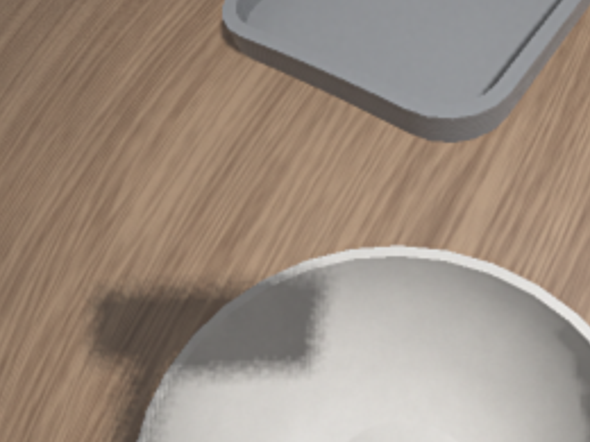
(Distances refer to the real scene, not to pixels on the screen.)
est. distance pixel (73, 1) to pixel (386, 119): 10 inches
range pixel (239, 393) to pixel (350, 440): 2 inches
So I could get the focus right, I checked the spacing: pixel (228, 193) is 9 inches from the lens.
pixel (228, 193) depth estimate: 9 inches
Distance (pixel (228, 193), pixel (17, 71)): 8 inches
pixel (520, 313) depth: 5 inches
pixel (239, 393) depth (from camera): 6 inches
